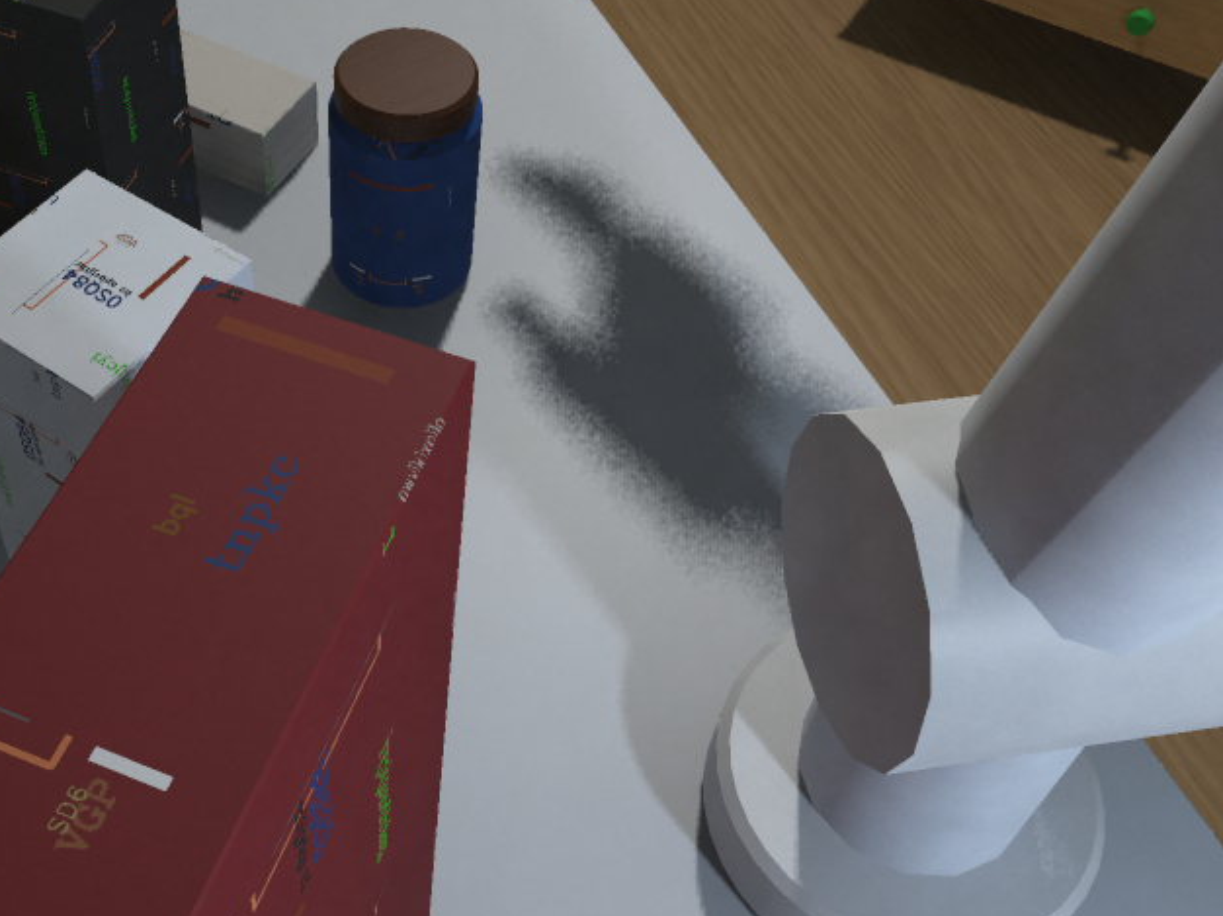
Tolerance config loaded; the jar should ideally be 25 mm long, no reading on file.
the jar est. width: 62 mm
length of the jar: 123 mm
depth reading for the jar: 641 mm
